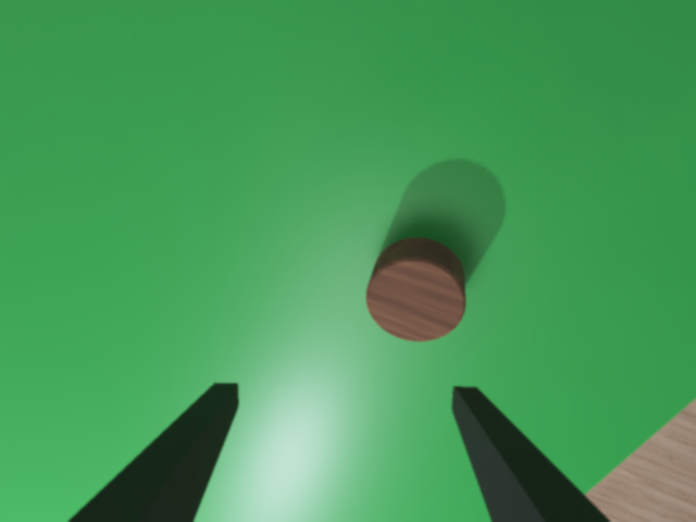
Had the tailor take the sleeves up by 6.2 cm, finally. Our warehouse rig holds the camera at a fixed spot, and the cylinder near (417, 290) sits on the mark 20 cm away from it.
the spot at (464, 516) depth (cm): 31.2
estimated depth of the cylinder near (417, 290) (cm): 20
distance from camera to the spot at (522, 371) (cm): 24
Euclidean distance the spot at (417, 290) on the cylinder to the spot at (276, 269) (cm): 8.9
